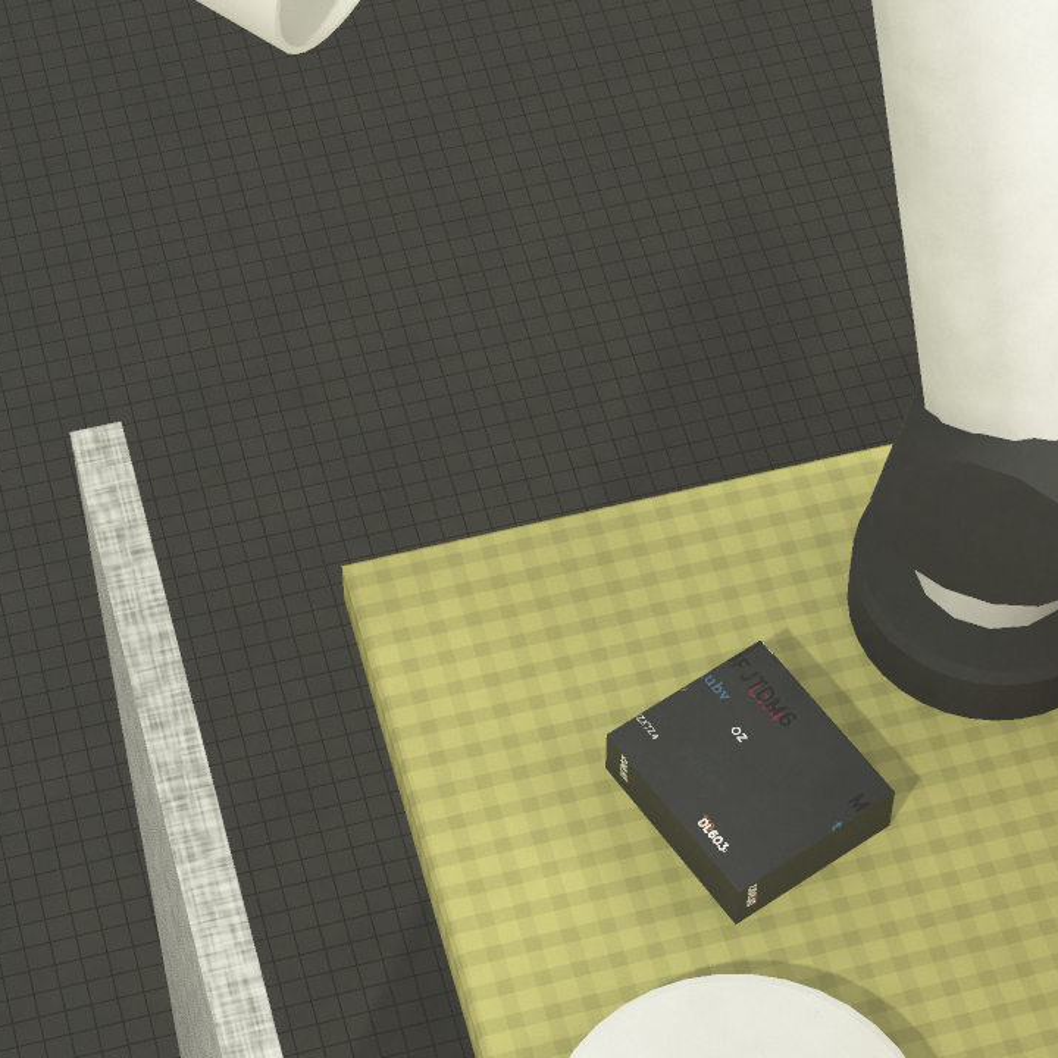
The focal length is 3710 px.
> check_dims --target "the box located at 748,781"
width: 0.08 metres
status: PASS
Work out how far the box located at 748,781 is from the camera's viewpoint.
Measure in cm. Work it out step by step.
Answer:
Actual size ≈ 8.0 cm (given)
Edge pixels: (670, 844), (826, 714)
Apparent size = √((826 − 670)² + (844 − 714)²) = 203 px
Distance = focal length × actual size / apparent size = 3710 × 8.0 / 203 = 146.2 cm
